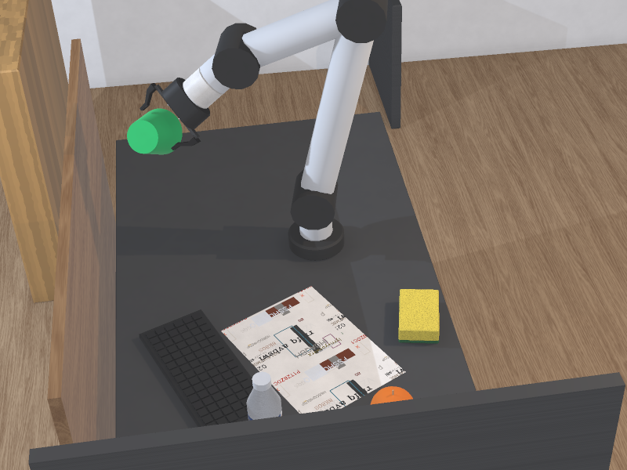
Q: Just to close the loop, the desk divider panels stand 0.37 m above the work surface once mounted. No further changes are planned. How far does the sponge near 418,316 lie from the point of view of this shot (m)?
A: about 2.07 m
